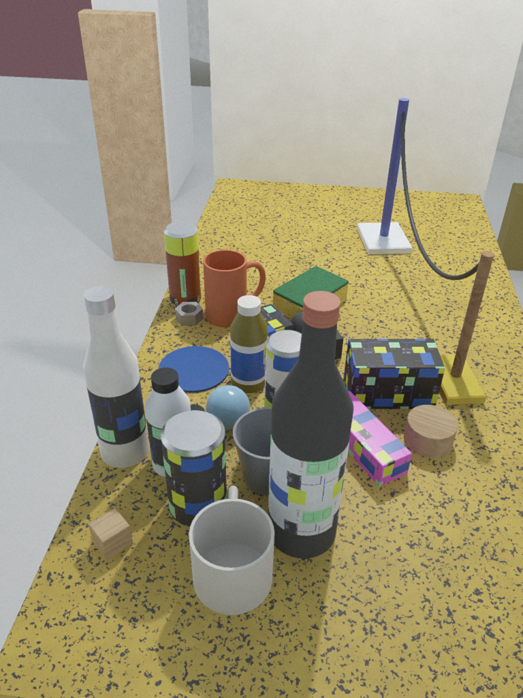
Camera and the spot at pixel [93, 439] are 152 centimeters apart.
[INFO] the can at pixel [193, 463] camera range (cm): 49.9
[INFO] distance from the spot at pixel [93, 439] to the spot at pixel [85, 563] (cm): 103
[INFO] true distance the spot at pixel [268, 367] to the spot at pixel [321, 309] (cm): 20.8
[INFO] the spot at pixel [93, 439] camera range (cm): 152
